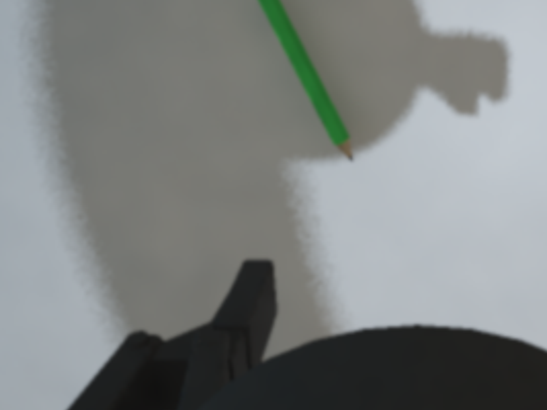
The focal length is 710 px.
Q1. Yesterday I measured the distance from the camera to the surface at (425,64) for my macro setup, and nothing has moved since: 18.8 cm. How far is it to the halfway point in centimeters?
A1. 9.4 cm

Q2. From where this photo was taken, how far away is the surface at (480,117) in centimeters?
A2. about 19.1 cm

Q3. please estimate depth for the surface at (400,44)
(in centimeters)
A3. about 18.7 cm

